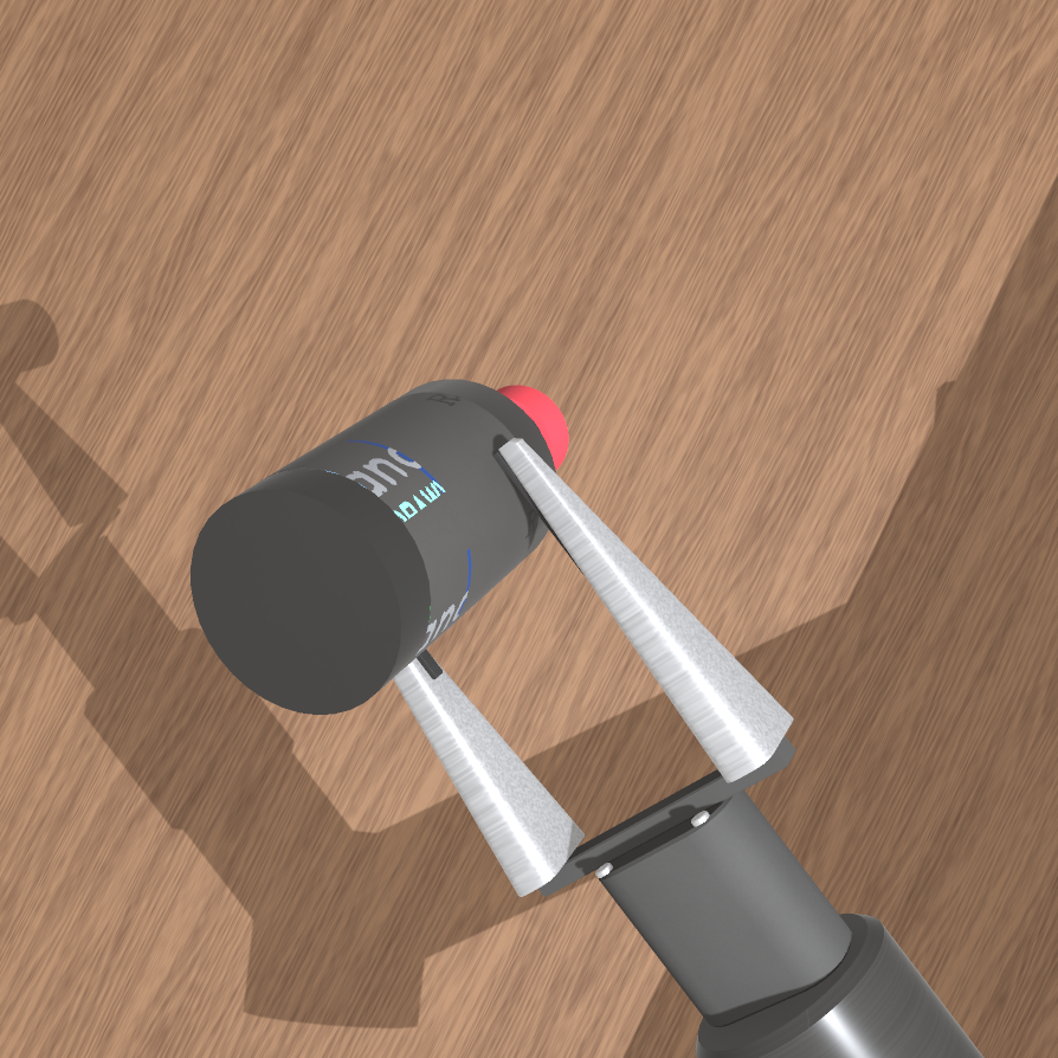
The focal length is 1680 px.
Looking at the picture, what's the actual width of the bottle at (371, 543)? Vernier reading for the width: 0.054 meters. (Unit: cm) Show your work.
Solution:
True size = 5.4 cm, as given
So the width is 5.4 cm.
